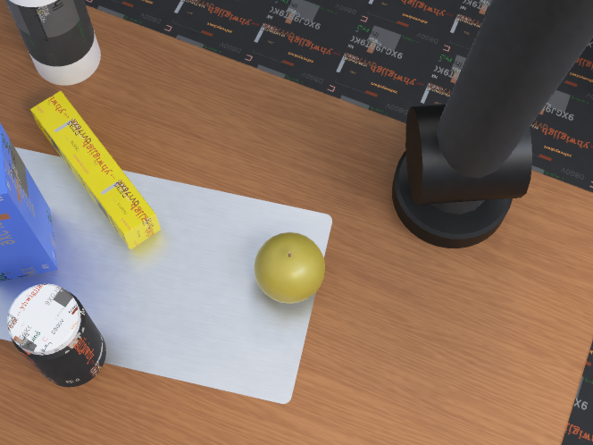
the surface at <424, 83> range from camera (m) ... 1.91
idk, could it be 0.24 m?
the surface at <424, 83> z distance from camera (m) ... 1.91
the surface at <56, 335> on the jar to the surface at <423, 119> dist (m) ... 0.39
